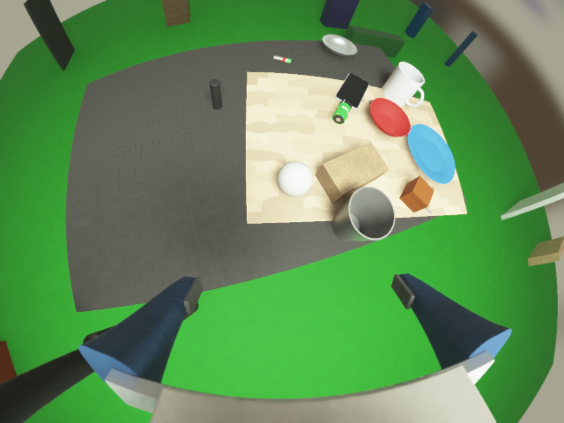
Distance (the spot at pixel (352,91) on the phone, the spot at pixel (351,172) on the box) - 29.7 cm.
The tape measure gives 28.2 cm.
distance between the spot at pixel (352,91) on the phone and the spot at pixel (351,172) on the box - 28.2 cm.
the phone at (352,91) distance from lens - 52.7 cm.
